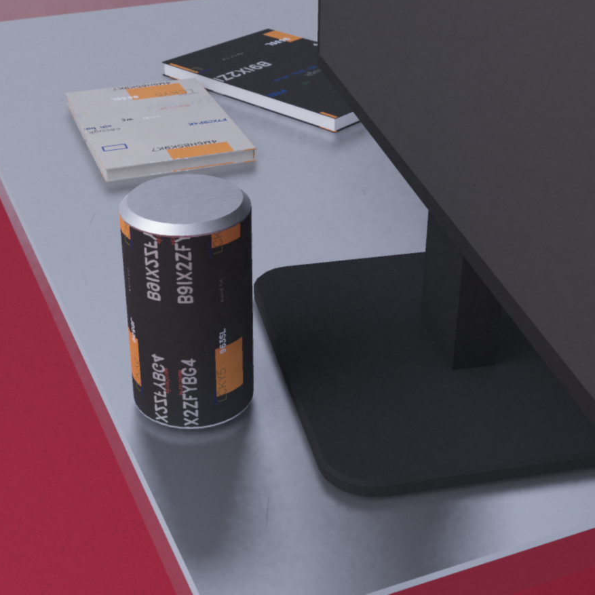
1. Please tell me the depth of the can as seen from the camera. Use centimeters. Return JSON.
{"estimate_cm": 52.3}
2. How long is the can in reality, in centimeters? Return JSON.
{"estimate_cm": 13.3}
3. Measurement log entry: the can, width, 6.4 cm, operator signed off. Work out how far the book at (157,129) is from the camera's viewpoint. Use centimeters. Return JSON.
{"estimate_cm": 90.5}
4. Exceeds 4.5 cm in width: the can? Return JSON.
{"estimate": true}
